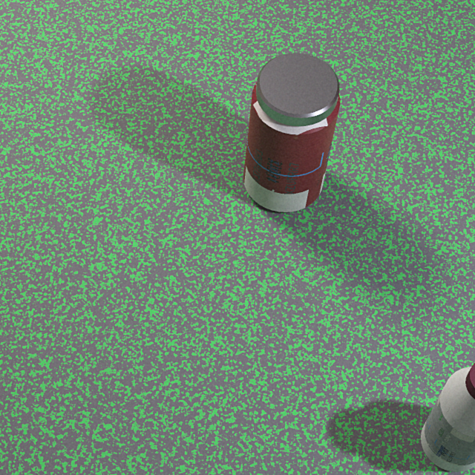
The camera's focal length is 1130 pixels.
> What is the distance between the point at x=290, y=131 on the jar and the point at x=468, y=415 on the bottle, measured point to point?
256 millimeters
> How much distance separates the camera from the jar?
888 millimeters
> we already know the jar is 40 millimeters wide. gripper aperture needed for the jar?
40 millimeters
